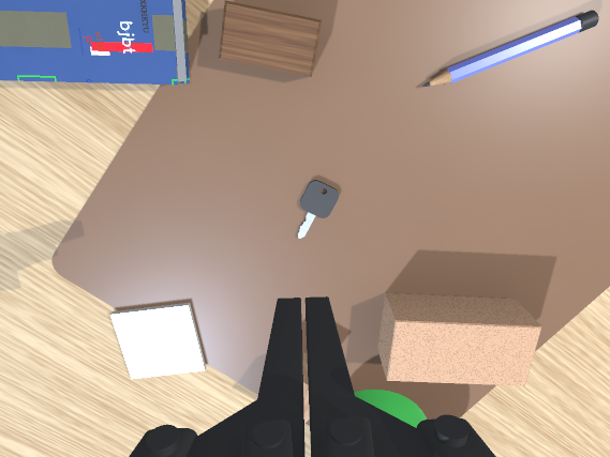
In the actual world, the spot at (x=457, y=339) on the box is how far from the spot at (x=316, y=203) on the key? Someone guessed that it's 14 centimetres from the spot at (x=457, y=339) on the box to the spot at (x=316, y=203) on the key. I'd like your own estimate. 13.3 centimetres
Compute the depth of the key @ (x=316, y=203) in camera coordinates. 29.2 centimetres
